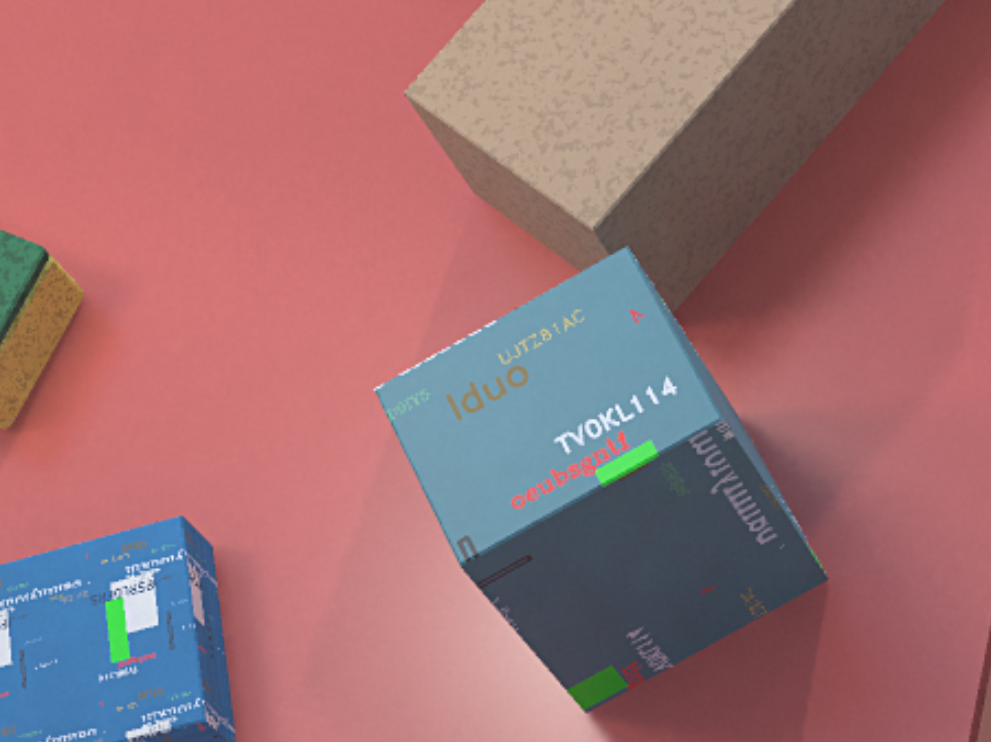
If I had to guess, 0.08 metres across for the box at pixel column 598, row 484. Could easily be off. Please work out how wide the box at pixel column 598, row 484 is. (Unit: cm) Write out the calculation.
Depth ≈ 111.9 cm
Endpoints: (460, 561), (733, 409)
Apparent size = √((733 - 460)² + (561 - 409)²) = 312 px
Focal length ≈ 3980 px
Physical size = depth × apparent size / focal length = 111.9 × 312 / 3980 = 8.8 cm
